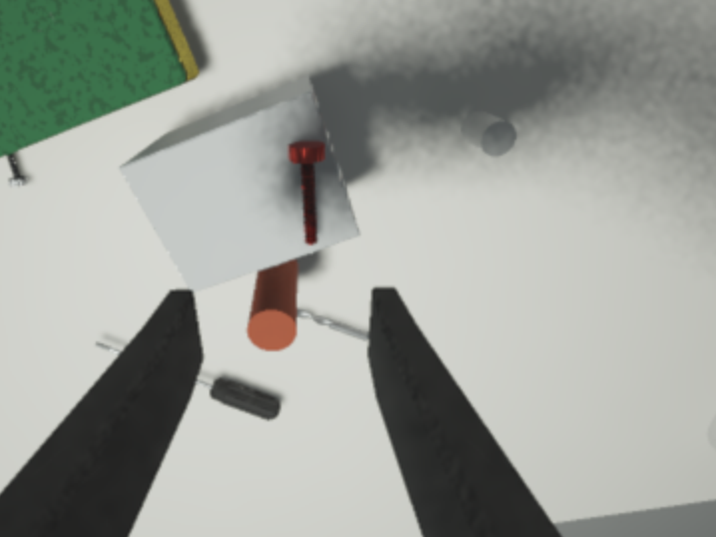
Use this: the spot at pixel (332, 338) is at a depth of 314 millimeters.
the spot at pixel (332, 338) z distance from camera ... 314 millimeters
